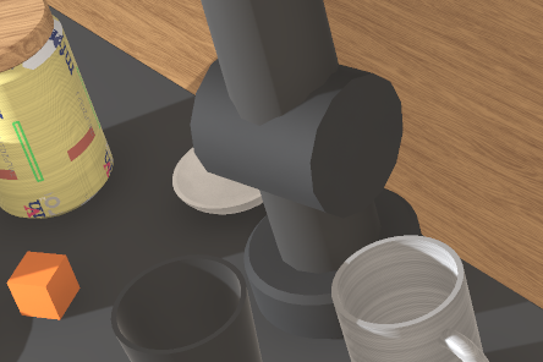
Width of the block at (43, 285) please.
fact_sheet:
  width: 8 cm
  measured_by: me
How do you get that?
Physical size = 8.0 cm (from the question)
Answer: 8.0 cm
